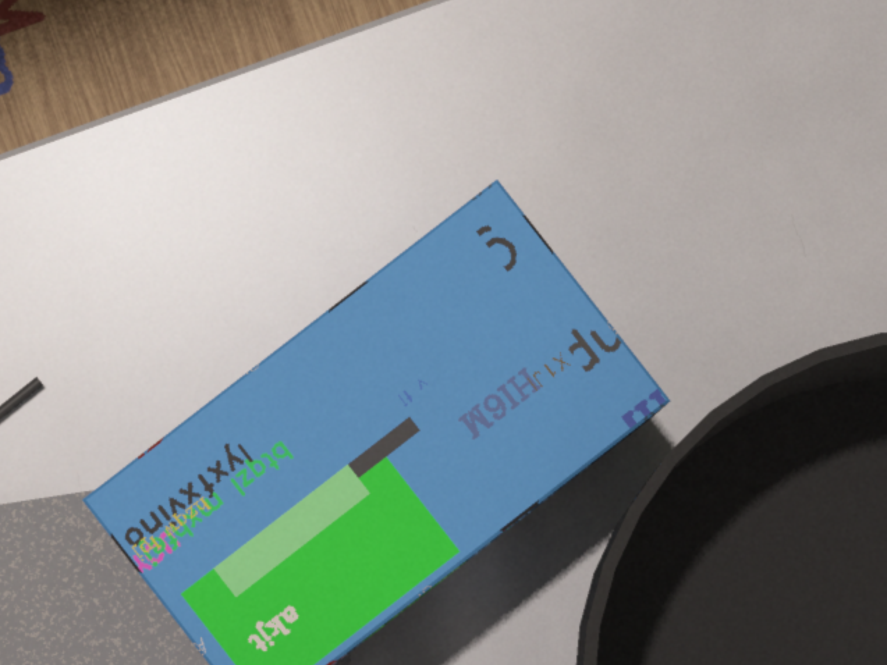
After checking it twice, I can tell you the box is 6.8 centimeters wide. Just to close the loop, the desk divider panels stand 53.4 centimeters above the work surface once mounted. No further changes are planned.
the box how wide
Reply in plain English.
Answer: The physical width of the box comes out to 6.8 centimeters.
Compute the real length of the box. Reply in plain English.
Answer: The span of the box along its longest direction is 12.6 centimeters.
